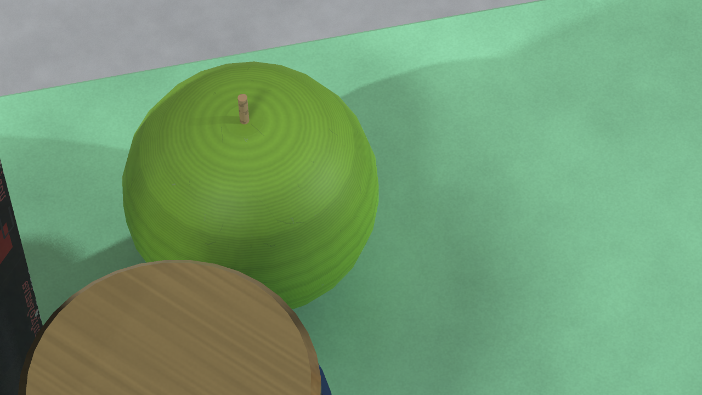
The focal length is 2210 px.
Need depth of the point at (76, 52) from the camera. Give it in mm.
1777mm
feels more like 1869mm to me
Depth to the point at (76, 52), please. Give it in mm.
1777mm
